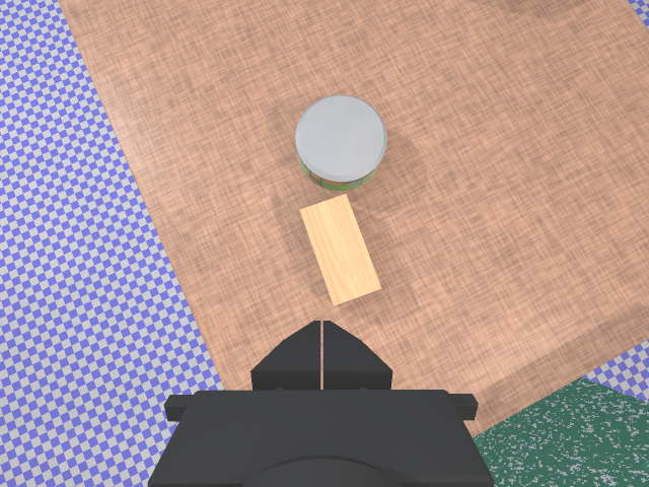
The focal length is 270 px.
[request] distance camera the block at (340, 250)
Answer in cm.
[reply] 24.1
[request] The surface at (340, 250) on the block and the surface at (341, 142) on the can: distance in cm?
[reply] 9.7
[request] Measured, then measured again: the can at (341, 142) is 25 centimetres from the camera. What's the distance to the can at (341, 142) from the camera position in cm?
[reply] 25
